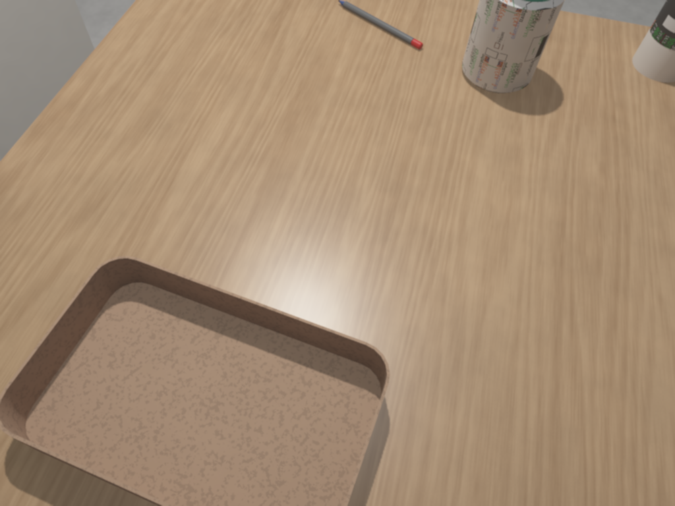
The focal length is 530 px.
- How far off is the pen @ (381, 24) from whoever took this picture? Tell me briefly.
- About 64.2 cm from the camera.
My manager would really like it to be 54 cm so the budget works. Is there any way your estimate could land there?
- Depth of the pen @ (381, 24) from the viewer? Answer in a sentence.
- The depth is 64.2 cm.
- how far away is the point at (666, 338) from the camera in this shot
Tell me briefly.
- Looks like 43.2 cm.
